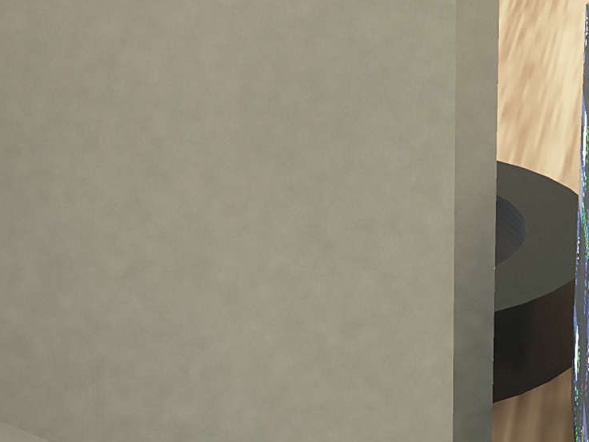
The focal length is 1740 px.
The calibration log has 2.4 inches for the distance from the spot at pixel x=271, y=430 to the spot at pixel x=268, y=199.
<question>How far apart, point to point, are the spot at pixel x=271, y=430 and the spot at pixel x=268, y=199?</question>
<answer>2.4 inches.</answer>
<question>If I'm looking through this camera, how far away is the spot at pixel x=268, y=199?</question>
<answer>15.6 inches.</answer>
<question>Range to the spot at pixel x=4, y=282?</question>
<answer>18.5 inches.</answer>
